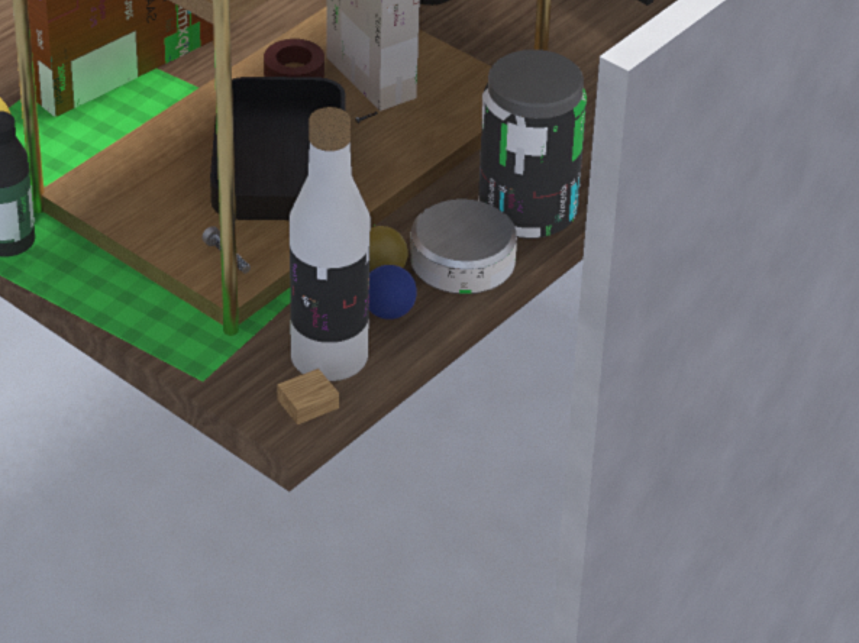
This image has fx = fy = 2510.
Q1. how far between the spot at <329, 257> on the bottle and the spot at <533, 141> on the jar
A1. 0.23 meters

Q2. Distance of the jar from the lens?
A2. 2 meters

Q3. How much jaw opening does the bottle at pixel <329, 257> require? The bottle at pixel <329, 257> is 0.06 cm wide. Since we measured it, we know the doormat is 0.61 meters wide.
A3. I think there's been a mix-up: it looks like 0.06 meters, not 0.06 cm.

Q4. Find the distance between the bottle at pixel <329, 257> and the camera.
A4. 1.86 meters

